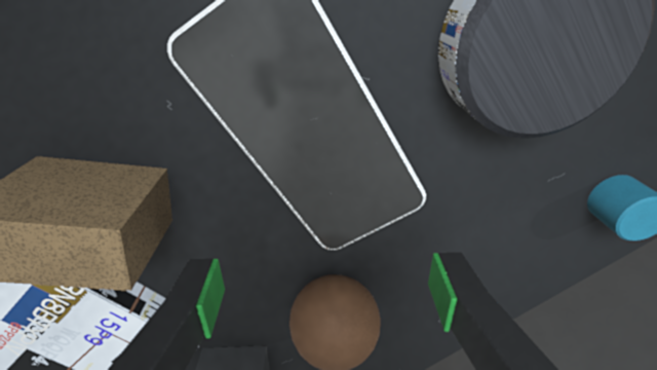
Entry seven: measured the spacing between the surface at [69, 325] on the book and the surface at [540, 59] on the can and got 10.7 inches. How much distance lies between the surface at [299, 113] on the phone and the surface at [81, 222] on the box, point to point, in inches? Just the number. 3.8
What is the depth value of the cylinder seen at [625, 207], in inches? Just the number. 7
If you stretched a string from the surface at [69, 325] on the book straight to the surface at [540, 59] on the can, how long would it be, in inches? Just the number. 10.7
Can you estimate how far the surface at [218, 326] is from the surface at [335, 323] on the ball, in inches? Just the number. 4
